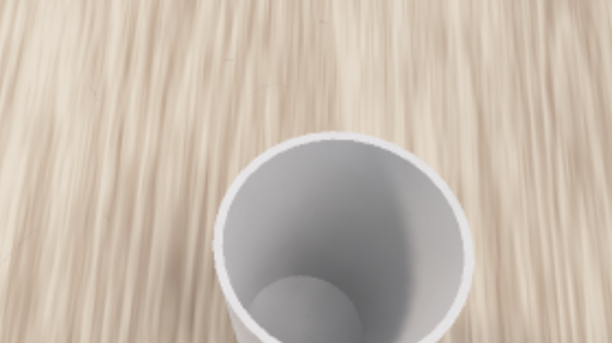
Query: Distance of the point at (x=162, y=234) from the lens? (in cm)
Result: Approximately 38.5 centimeters.
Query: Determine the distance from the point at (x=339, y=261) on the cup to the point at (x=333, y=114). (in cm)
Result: Looks like 9.3 centimeters.
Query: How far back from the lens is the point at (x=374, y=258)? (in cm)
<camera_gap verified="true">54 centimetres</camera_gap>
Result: From what you told me, 54 centimeters.
